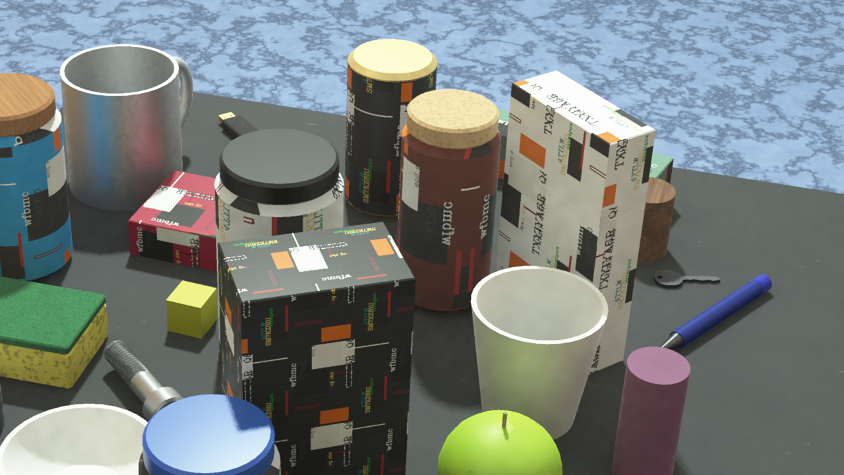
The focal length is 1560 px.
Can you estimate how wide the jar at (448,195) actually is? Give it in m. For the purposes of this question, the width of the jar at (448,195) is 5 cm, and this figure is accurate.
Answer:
The physical width of the jar at (448,195) comes out to 0.05 metres.
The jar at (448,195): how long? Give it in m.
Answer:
The true length of the jar at (448,195), not its pixel size, is 0.119 metres.
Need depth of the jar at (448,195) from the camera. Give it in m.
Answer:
The distance from the camera to the jar at (448,195) is 0.791 metres.
